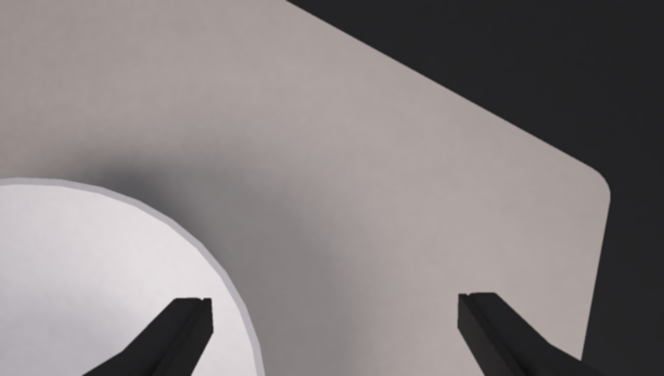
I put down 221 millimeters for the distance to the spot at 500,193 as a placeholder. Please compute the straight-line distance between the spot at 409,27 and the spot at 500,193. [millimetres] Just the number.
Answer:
128
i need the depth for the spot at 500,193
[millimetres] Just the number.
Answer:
293
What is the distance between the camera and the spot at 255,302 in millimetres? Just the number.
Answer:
231
